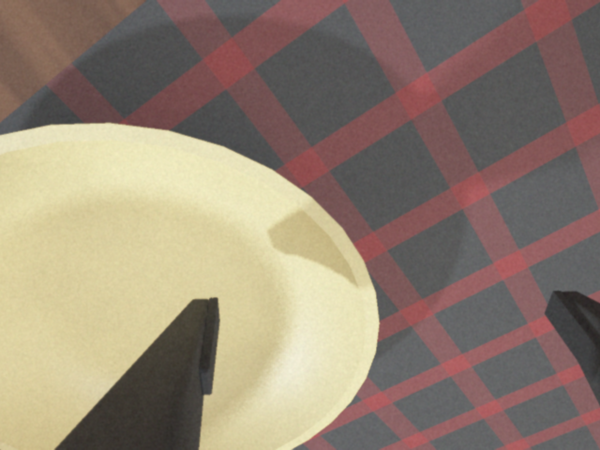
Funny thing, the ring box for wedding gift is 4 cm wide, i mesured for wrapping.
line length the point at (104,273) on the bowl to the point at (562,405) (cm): 15.8
